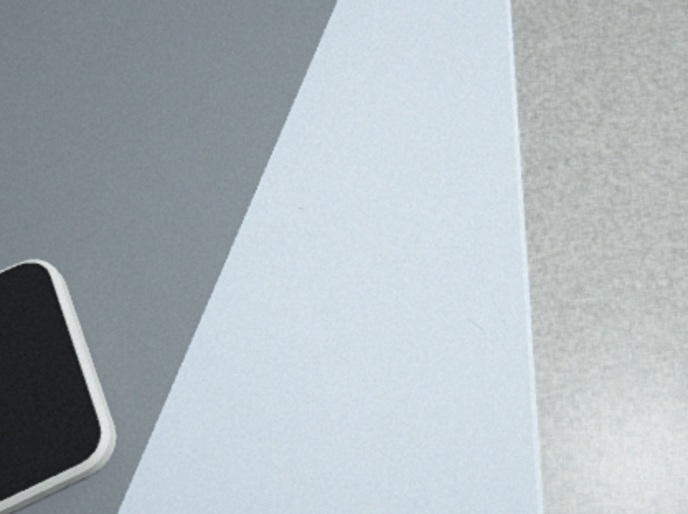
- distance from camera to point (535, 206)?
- 102.7 centimeters
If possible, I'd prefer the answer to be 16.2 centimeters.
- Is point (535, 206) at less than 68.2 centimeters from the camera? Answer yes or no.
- no
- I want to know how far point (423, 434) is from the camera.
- 18.5 centimeters
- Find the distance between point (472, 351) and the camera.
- 19.7 centimeters
